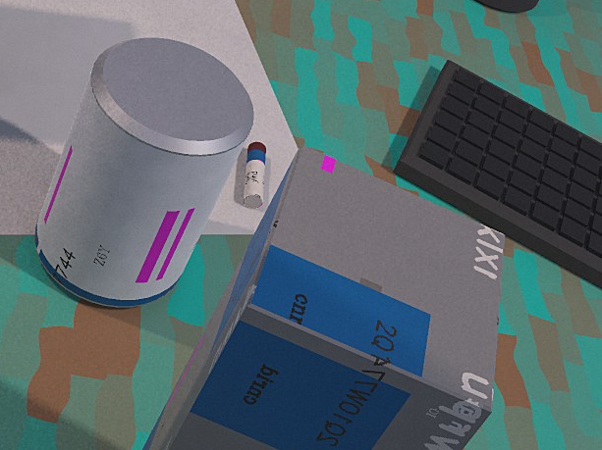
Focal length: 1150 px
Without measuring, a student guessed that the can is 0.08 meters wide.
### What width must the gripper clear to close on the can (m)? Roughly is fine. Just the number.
0.07

